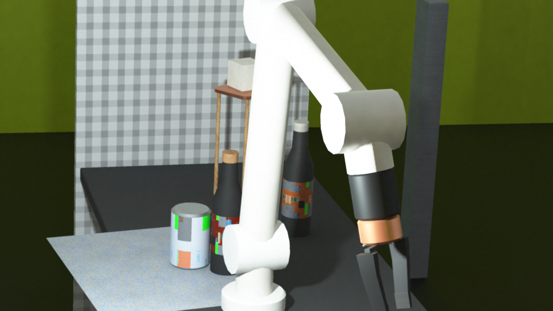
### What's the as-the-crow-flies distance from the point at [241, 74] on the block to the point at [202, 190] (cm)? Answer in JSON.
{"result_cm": 28}

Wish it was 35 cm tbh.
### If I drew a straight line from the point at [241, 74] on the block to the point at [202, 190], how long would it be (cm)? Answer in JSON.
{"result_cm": 28}

